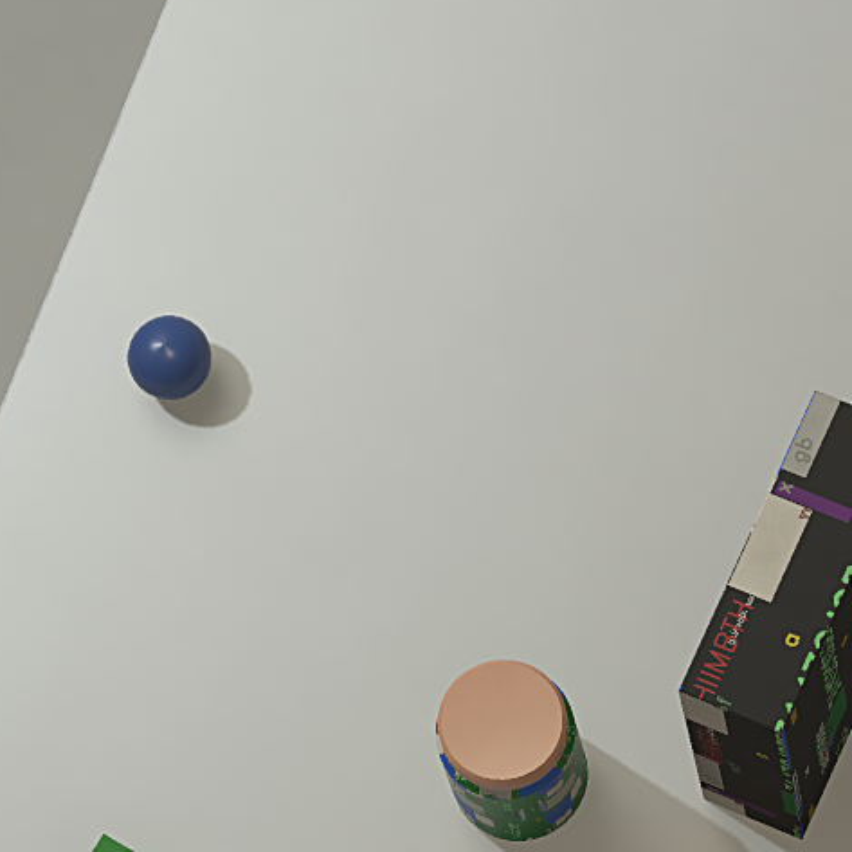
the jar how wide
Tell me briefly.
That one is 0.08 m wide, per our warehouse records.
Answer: 0.08 m
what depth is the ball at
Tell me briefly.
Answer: Depth: 4.19 m.
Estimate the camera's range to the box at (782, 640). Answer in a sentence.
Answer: It's 3.89 m away.
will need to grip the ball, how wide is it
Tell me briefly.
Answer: 0.05 m
